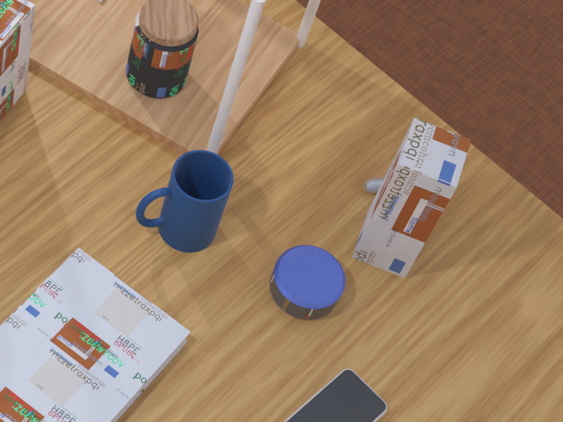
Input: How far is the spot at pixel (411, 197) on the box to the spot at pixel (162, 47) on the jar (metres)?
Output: 0.35m
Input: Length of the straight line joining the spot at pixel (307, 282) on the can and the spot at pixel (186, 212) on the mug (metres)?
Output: 0.16m
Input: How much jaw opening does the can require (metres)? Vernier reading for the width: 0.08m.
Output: 0.08m
